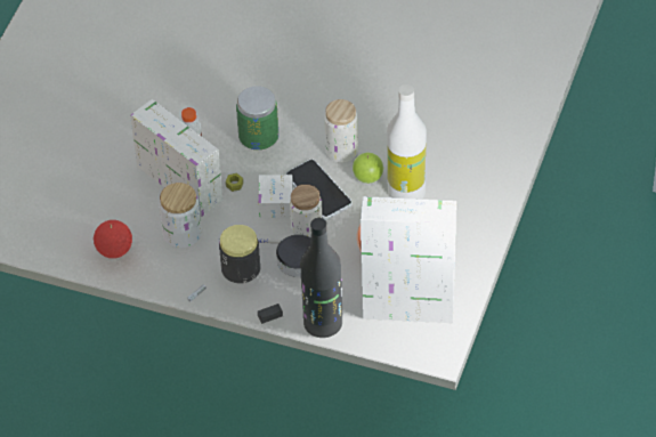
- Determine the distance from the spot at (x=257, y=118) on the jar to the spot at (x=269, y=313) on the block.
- 44 centimeters.
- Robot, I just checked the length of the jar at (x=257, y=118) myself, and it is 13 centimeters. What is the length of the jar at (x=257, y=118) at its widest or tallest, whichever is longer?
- 13 centimeters.
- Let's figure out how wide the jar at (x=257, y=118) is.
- 8 centimeters.
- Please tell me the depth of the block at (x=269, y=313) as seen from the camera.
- 495 centimeters.
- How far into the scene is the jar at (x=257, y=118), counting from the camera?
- 516 centimeters.
